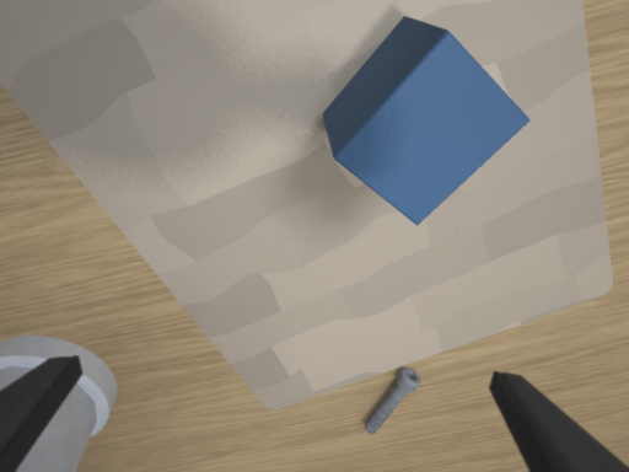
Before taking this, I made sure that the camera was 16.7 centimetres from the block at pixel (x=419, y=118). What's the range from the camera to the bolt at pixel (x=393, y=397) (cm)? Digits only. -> 33.7
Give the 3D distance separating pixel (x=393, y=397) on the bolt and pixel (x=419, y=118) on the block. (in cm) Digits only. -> 24.2
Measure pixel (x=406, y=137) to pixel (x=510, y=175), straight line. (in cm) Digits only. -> 11.8
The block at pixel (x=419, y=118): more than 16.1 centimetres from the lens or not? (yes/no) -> yes
